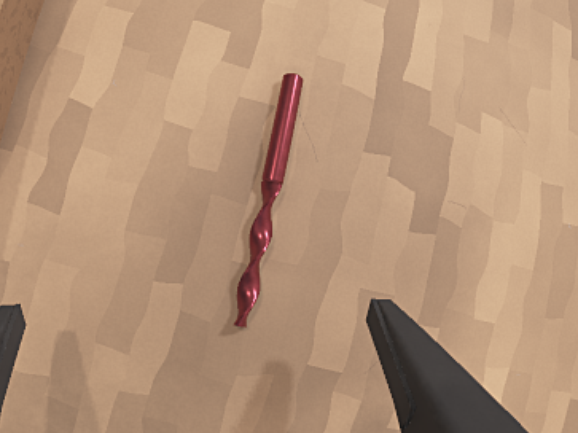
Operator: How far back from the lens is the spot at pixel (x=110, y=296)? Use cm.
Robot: 14.6
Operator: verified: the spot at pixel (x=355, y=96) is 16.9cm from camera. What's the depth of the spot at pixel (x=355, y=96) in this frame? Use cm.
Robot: 16.9
